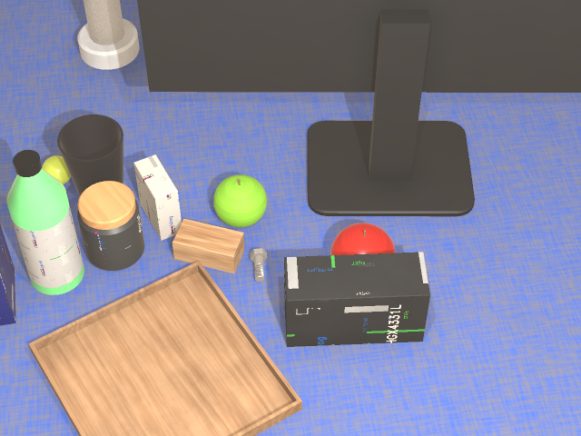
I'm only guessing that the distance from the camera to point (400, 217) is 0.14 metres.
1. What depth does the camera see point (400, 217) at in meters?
Around 1.44 metres
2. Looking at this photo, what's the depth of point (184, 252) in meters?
Around 1.37 metres
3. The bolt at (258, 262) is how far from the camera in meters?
Around 1.37 metres
